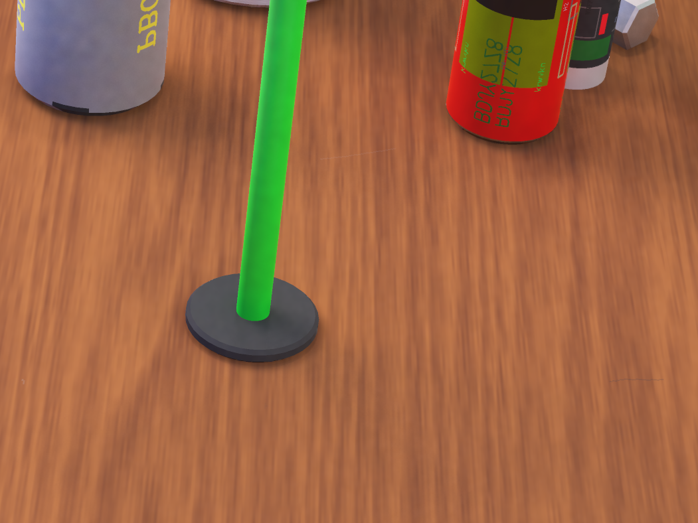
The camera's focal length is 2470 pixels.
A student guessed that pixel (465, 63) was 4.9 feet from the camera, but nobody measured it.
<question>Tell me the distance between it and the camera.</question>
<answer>4.6 feet</answer>
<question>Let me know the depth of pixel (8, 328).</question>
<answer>4 feet</answer>
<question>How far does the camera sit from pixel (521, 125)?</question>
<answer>4.6 feet</answer>
